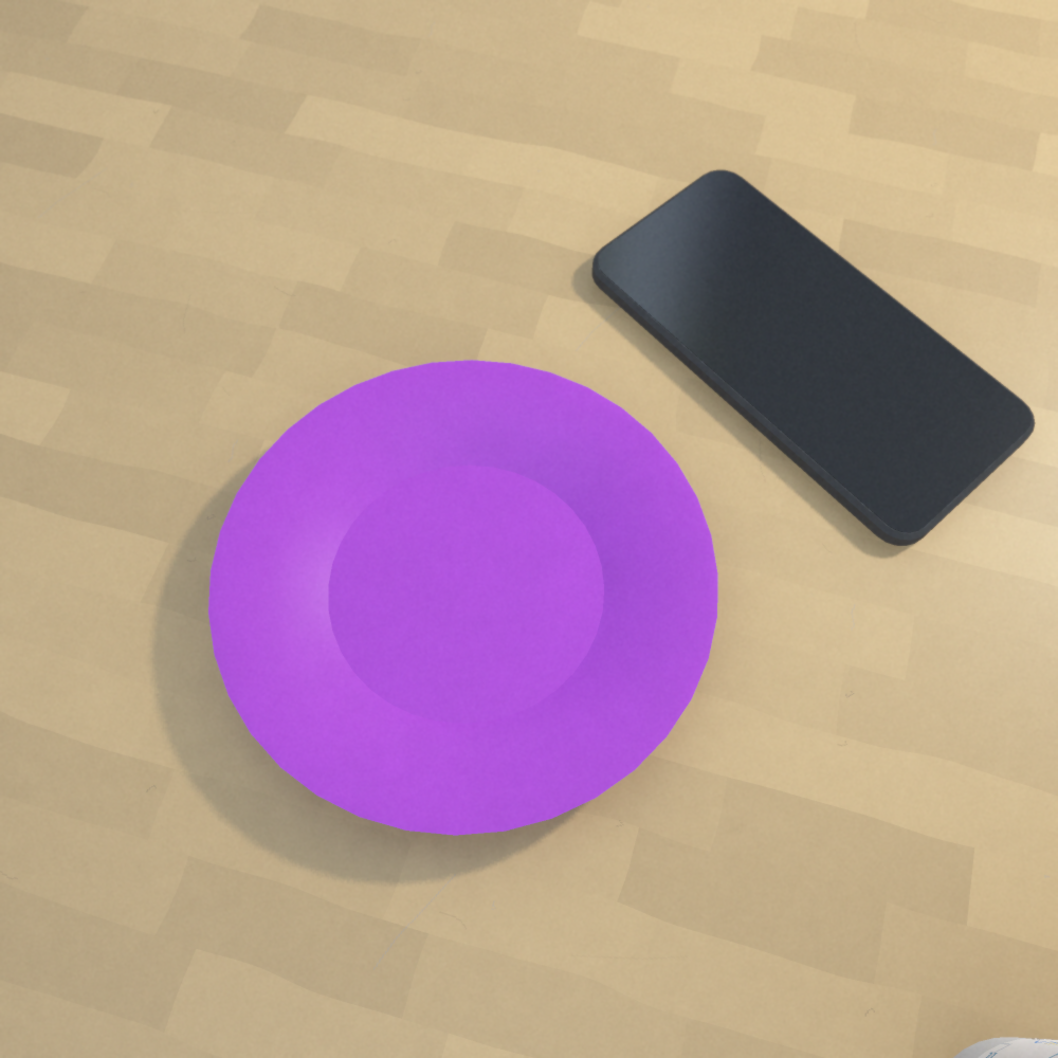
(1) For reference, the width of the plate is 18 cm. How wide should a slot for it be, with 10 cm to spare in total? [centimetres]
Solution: 28 cm
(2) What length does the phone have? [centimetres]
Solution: 17.9 cm
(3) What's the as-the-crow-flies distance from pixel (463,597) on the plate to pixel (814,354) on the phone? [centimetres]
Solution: 17.5 cm
